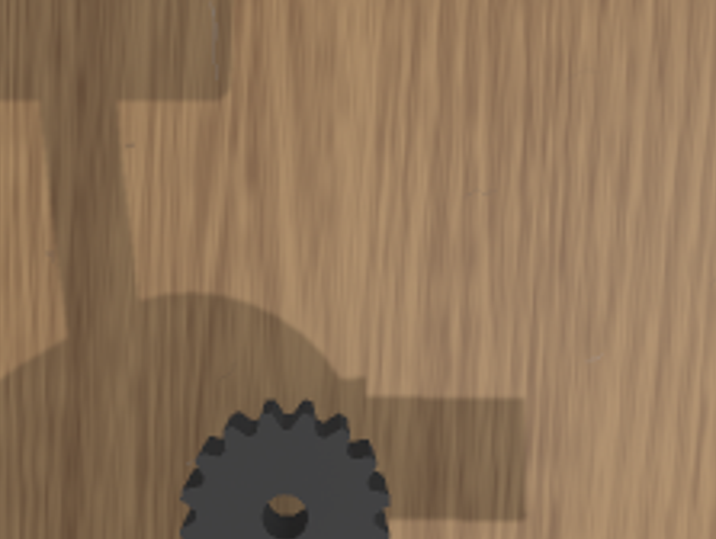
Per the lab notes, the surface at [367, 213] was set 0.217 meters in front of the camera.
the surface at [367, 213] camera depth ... 0.217 meters
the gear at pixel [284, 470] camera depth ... 0.199 meters
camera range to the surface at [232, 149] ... 0.216 meters
